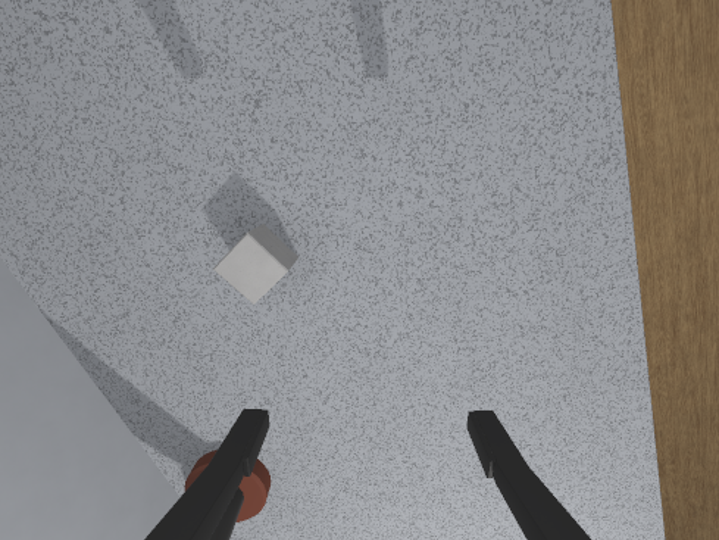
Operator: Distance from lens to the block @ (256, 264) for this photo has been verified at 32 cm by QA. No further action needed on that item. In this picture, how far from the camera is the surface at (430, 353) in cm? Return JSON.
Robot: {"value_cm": 41}
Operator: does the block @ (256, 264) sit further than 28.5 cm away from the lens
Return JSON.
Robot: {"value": true}
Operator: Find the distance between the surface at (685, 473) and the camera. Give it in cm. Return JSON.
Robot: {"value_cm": 197.9}
